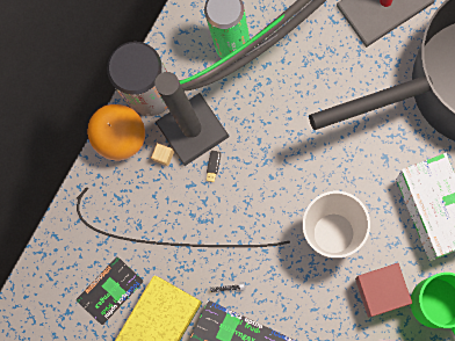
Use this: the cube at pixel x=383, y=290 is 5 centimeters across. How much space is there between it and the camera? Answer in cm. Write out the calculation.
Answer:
Actual size ≈ 5.0 cm (given)
Edges: (361, 297), (404, 283)
Apparent size = sqrt((404 - 361)^2 + (297 - 283)^2) = 45 px
Focal length ≈ 760 px
Depth = focal length * actual size / apparent size = 760 * 5.0 / 45 = 84.4 cm
